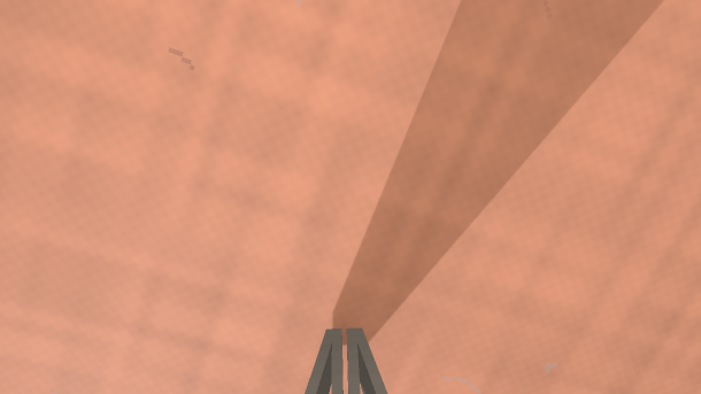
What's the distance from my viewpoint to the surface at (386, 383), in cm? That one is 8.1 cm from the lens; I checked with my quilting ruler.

8.1 cm

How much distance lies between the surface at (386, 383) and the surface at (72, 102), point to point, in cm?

About 5.4 cm

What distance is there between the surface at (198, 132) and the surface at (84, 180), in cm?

About 1.5 cm

